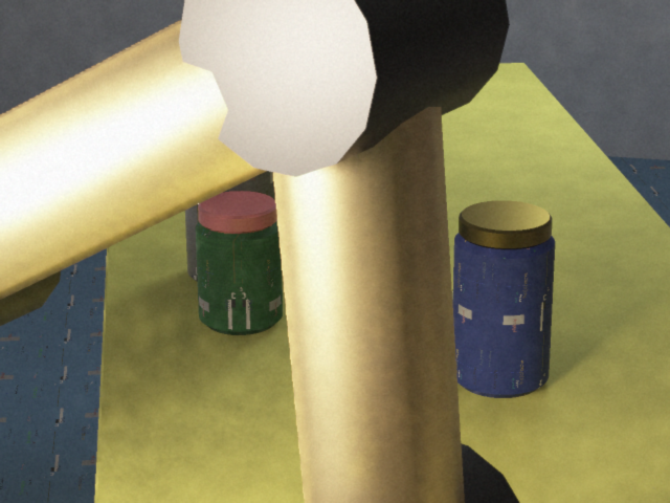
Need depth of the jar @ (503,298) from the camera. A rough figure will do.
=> 118 centimeters
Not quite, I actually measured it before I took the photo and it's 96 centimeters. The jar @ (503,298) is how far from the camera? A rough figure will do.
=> 96 centimeters
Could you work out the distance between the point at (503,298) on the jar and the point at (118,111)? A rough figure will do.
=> 42 centimeters
